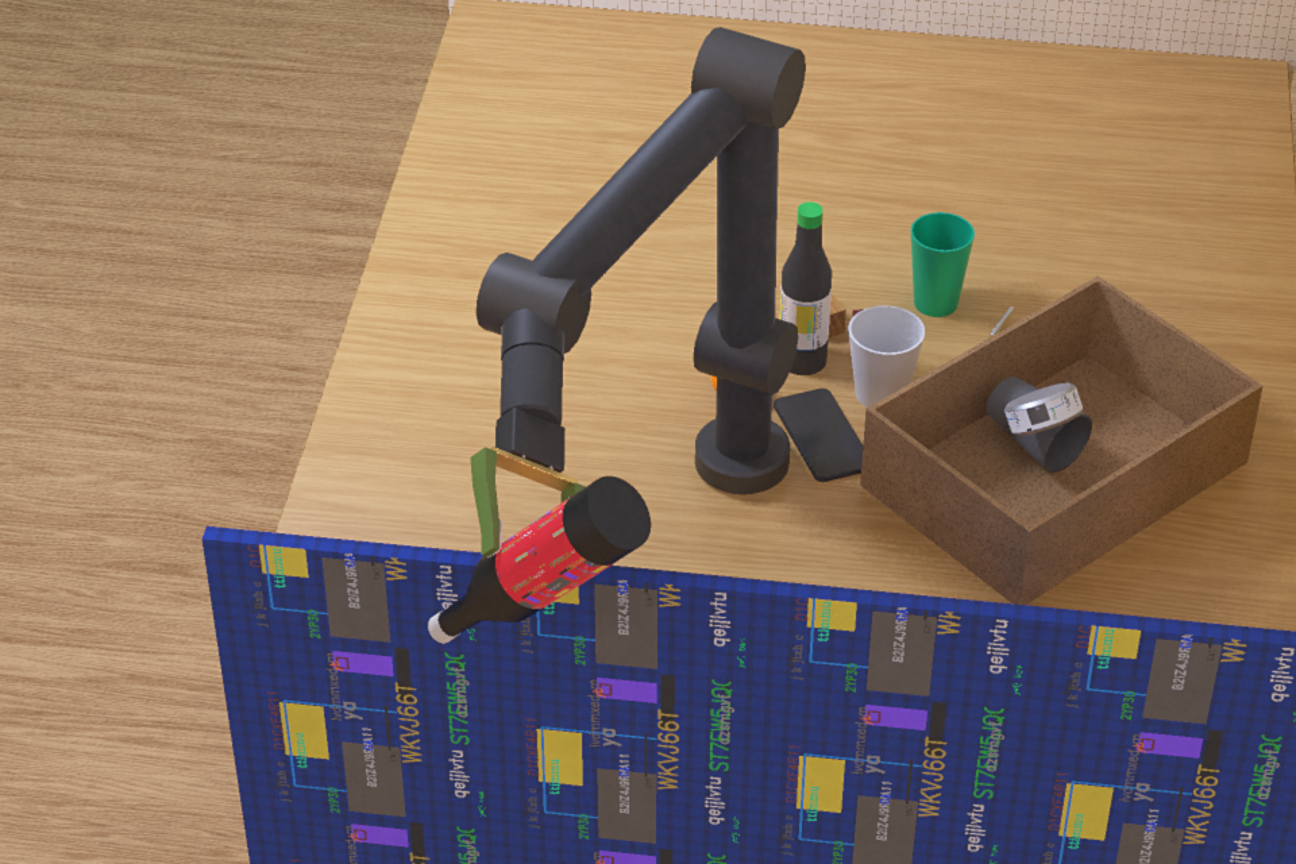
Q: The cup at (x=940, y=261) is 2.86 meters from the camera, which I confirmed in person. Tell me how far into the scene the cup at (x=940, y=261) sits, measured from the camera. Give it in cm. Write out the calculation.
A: Distance from the camera = 286.0 cm (your figure)
No estimate is needed, so the answer is 286.0 cm.
